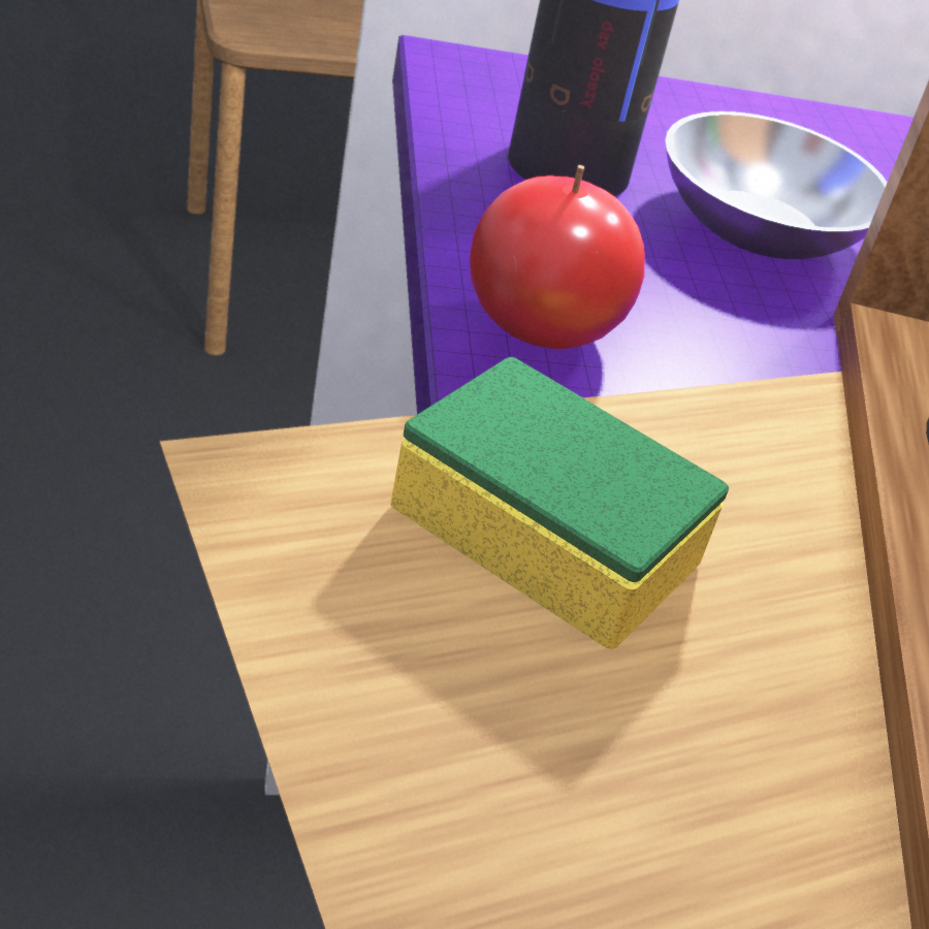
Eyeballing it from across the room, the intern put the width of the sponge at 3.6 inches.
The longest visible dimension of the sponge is 3.8 inches.
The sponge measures 2.6 inches across.
